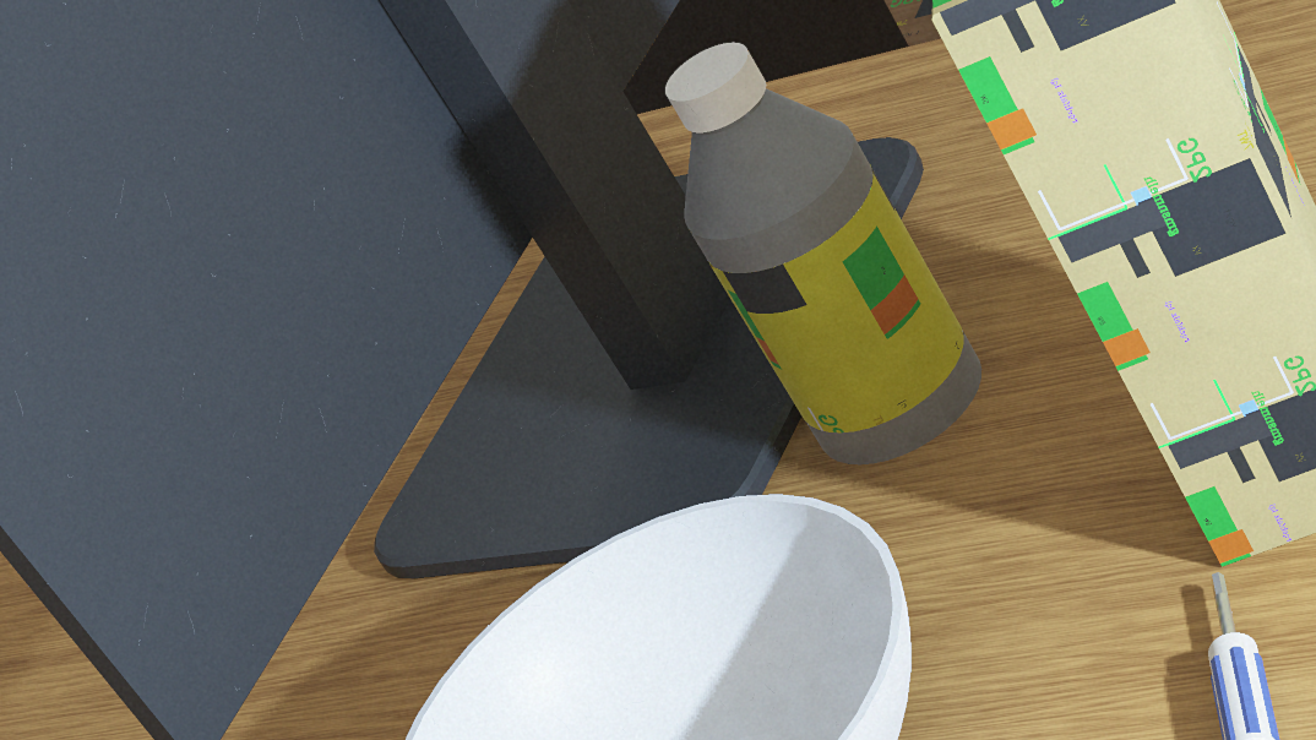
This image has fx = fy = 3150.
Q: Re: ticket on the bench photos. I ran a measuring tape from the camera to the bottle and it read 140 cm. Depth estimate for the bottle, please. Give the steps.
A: Depth = 140.0 cm (from the question)
Answer: 140.0 cm
